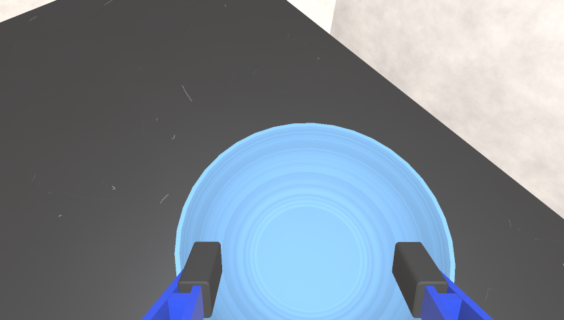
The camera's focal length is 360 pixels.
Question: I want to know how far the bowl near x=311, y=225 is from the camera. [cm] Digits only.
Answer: 29.4

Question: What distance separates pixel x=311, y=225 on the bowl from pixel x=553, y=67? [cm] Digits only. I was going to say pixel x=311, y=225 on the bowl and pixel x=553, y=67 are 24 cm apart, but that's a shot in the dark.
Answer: 50.5

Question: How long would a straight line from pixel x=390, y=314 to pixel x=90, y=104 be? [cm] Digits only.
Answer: 32.9

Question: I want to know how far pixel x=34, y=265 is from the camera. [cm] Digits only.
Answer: 27.6

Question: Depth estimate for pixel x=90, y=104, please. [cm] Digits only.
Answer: 35.5

